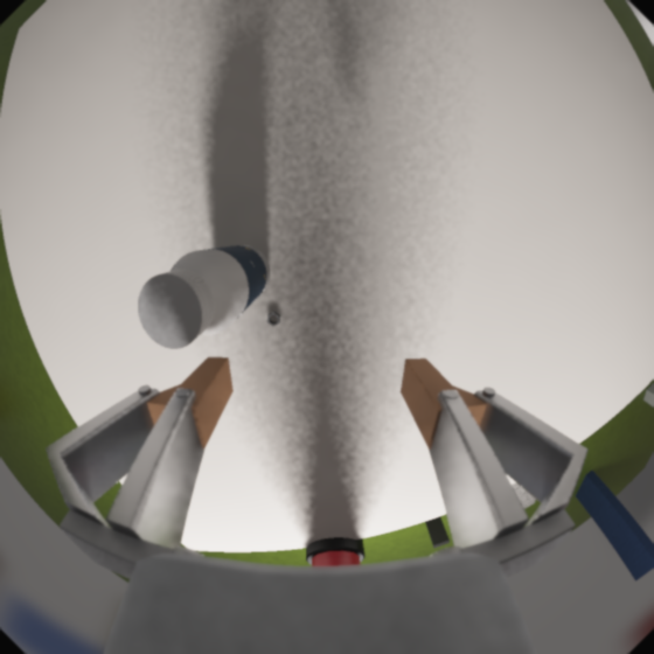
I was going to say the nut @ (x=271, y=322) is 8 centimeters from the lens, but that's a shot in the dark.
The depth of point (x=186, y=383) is 9 centimeters.
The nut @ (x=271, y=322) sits 21 centimeters from the camera.
